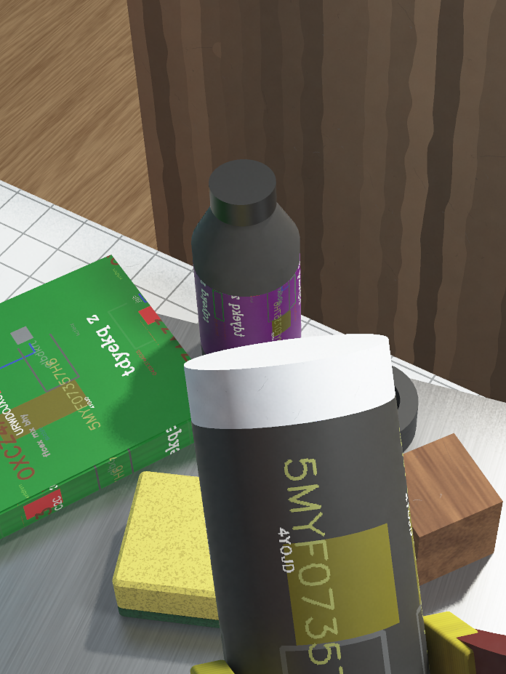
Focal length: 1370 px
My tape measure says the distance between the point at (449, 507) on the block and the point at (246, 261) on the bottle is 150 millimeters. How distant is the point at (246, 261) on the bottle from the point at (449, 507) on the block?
150 millimeters
